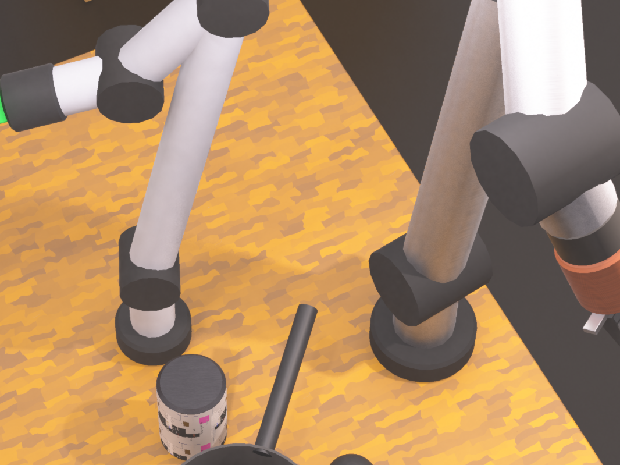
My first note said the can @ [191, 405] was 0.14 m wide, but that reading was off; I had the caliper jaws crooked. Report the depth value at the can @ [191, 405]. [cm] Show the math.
Real size ~ 7.3 cm
Edges: (157, 409), (226, 404)
Size in the image = sqrt((226 - 157)**2 + (409 - 404)**2) = 69 px
Focal length ~ 2190 px
Distance from the camera = focal length * real size / size in the image = 2190 * 7.3 / 69 = 231.7 cm
